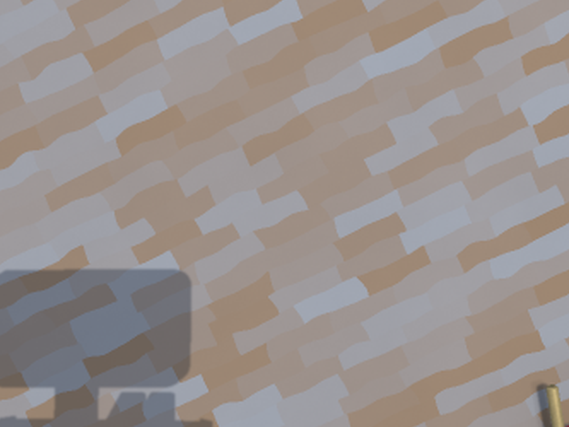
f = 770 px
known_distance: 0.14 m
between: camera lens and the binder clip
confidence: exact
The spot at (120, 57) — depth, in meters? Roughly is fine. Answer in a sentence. The depth of the spot at (120, 57) is 0.28 m.
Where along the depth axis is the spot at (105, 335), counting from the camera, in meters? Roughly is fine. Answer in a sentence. The z-distance from the camera to the spot at (105, 335) is 0.29 m.
